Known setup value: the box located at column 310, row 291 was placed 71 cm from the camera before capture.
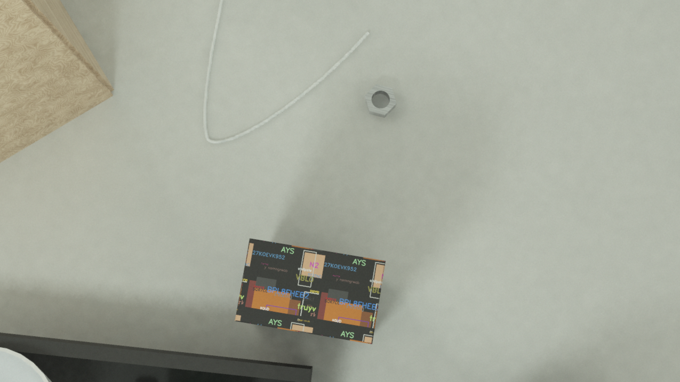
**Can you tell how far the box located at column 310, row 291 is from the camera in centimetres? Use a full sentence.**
Measured from the camera, the box located at column 310, row 291 is 71 cm away.

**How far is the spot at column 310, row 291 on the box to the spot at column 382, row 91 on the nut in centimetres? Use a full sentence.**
The distance from the spot at column 310, row 291 on the box to the spot at column 382, row 91 on the nut is 22.8 cm.

